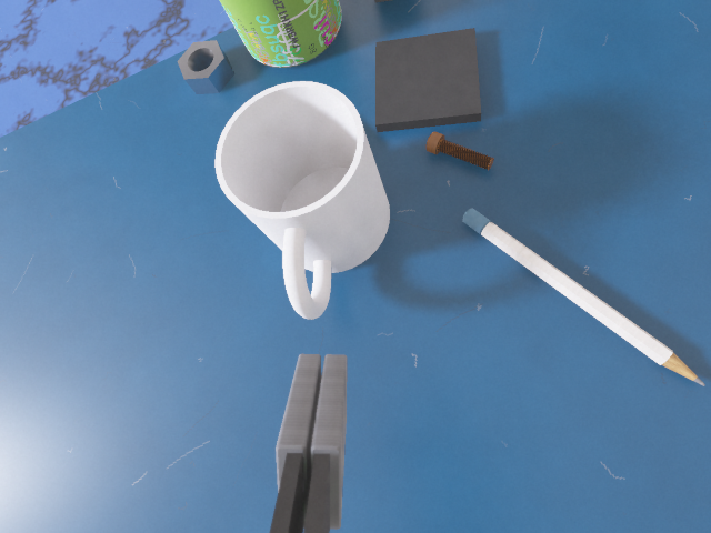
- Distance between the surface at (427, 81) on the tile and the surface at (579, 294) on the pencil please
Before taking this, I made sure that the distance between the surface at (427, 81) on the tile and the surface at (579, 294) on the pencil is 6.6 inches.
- 6.6 inches
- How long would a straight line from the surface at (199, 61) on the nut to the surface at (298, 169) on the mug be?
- 5.5 inches
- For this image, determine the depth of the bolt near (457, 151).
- 11.7 inches
